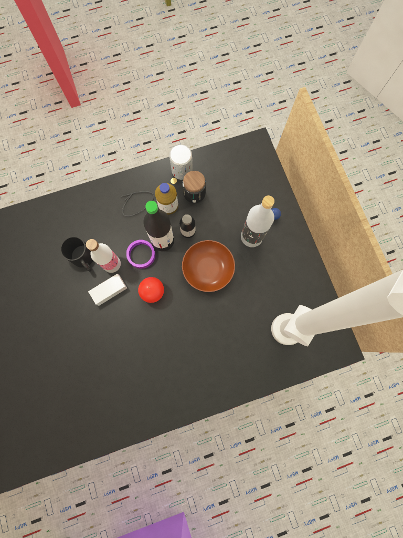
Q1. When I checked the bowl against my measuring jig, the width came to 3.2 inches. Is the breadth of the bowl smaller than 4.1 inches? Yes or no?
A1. Yes

